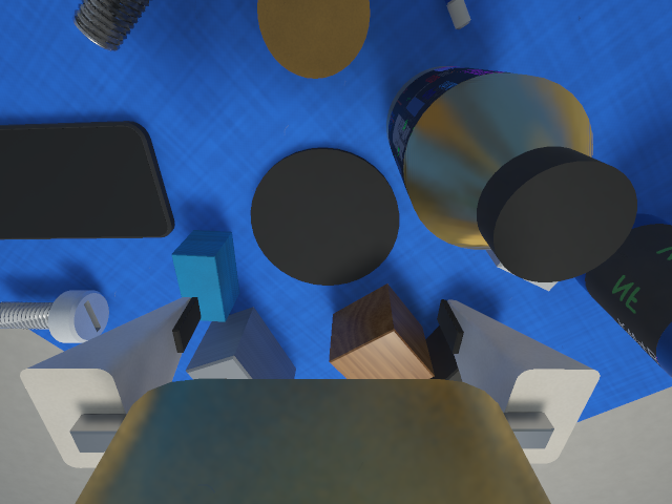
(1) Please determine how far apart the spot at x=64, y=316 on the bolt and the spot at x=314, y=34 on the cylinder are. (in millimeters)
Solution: 239 mm
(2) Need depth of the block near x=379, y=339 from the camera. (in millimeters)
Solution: 212 mm
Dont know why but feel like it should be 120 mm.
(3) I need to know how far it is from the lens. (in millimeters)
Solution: 212 mm
